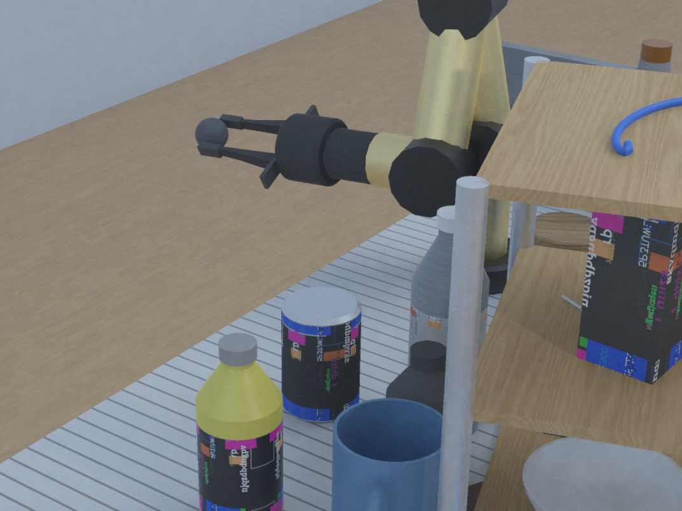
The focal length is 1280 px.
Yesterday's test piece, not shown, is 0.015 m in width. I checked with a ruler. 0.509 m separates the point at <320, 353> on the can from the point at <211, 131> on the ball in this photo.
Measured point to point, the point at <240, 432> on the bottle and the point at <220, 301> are 2.191 m apart.
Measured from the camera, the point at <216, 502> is 1.188 m away.
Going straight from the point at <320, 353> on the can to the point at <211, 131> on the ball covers 0.509 m.
